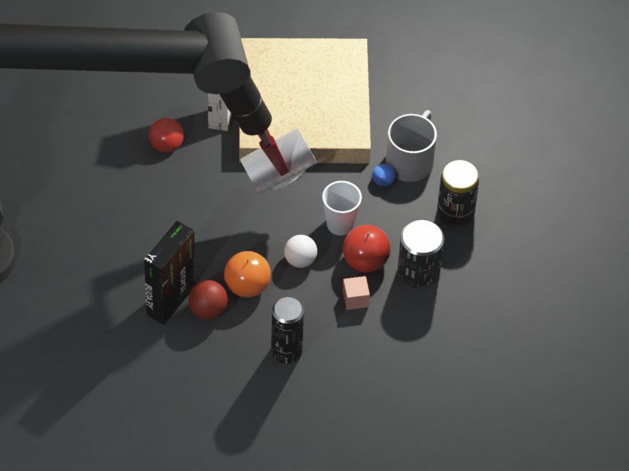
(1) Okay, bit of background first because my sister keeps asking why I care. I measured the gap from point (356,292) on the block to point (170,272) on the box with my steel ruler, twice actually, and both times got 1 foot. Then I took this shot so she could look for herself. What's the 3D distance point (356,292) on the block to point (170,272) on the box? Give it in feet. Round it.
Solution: 1 foot
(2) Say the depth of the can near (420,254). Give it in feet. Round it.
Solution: about 14 feet
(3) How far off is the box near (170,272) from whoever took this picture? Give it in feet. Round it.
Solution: about 13 feet
